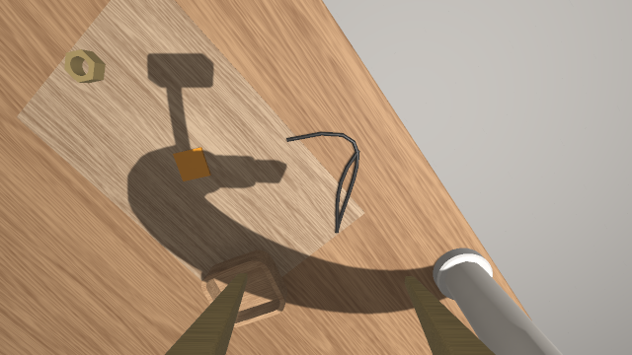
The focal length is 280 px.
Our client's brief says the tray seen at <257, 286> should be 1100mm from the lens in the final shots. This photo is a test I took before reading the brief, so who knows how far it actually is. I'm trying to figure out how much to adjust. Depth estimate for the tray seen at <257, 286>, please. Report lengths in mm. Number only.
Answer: 497
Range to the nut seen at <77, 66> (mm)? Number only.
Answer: 396
